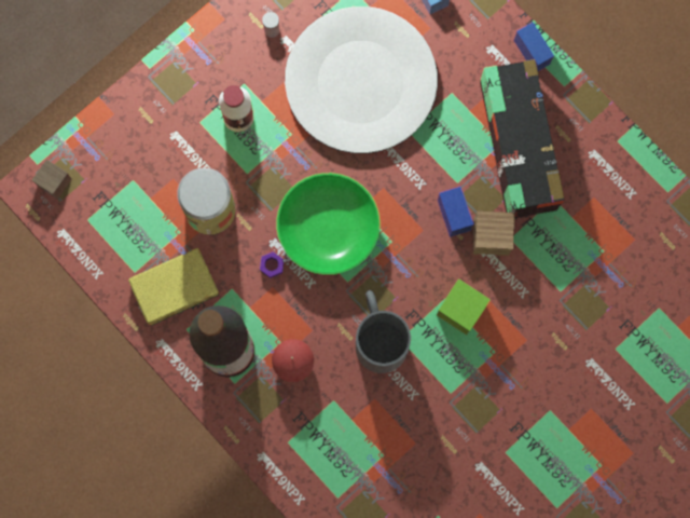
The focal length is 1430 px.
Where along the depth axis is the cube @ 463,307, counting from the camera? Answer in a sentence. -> The cube @ 463,307 is at a depth of 2.02 m.
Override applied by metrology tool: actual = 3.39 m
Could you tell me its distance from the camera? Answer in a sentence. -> Along the camera's viewing axis, the cube @ 463,307 is 3.39 m out.
